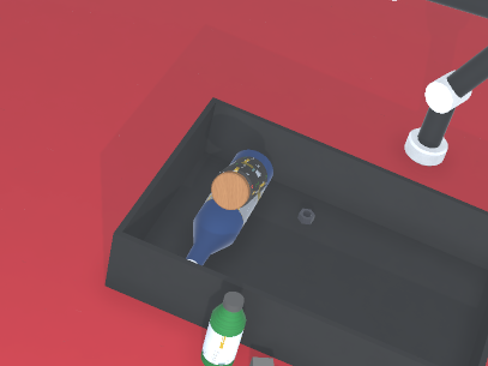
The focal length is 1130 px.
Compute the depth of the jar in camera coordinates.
Approx. 1.79 m.
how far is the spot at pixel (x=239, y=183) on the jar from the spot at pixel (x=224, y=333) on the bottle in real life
Approx. 0.26 m.
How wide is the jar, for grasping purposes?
Approx. 0.06 m.
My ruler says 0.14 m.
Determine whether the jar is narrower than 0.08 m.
No.
